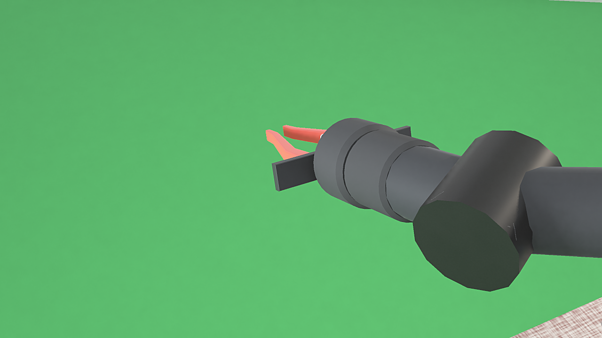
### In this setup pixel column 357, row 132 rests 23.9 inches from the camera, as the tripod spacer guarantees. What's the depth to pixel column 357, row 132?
23.9 inches.

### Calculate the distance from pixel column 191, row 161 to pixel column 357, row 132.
94 inches.

